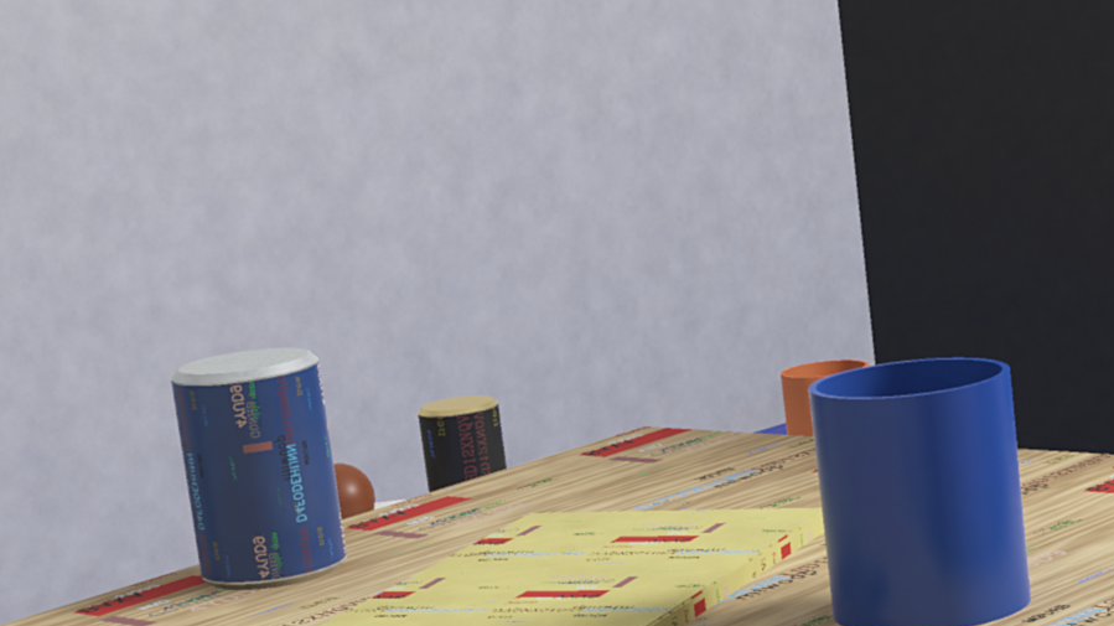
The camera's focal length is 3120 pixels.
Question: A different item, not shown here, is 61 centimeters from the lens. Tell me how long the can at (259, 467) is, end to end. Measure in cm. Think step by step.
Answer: Distance ≈ 155.0 cm
Endpoints: (242, 352), (276, 587)
Span in the image = √((276 − 242)² + (587 − 352)²) = 237 px
Actual span = distance × span in the image ÷ focal length = 155.0 × 237 ÷ 3120 = 11.8 cm
